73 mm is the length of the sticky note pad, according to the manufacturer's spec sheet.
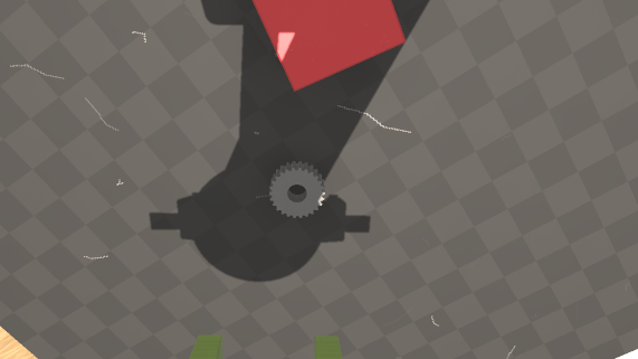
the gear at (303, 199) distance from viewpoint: 248 mm
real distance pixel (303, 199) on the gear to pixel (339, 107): 50 mm
